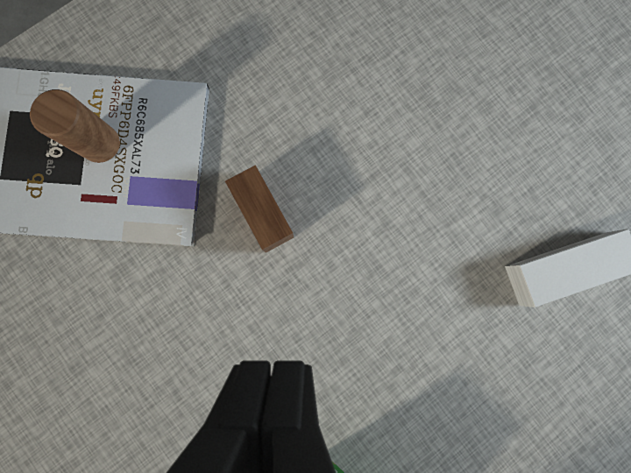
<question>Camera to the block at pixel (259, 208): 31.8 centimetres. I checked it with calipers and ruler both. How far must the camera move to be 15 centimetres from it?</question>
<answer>Going by the figure you gave, it's 16.8 centimetres.</answer>
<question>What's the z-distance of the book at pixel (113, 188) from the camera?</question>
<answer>The camera is 34.1 centimetres from the book at pixel (113, 188).</answer>
